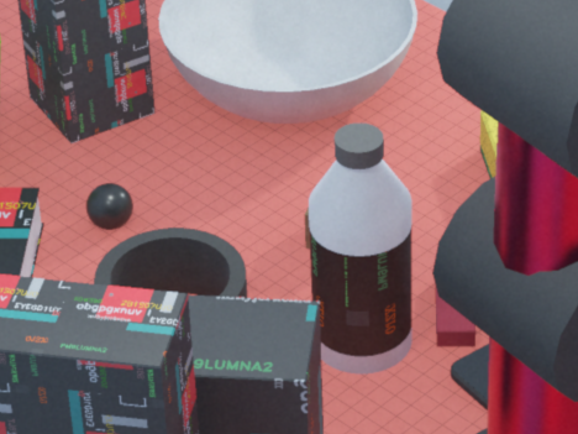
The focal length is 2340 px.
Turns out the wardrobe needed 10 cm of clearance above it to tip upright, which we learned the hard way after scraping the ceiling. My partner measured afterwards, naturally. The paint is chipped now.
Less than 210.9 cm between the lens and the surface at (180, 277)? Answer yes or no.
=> Yes.
